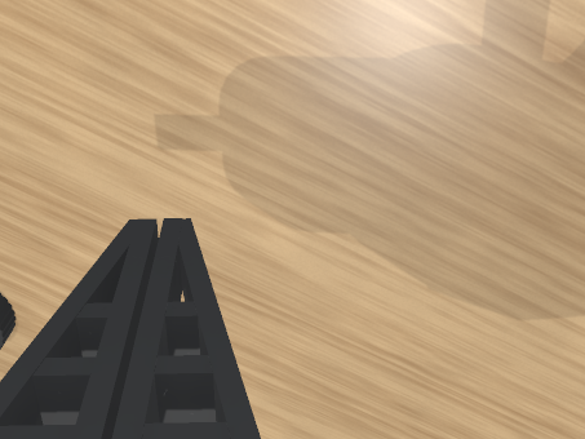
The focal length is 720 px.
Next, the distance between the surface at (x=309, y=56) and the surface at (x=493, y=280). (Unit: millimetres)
104

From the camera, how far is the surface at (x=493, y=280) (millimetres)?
254

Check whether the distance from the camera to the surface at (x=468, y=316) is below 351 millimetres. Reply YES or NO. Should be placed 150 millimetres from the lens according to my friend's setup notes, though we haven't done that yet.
YES.

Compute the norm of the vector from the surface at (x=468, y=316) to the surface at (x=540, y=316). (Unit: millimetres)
25

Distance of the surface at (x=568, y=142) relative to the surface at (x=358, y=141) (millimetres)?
64

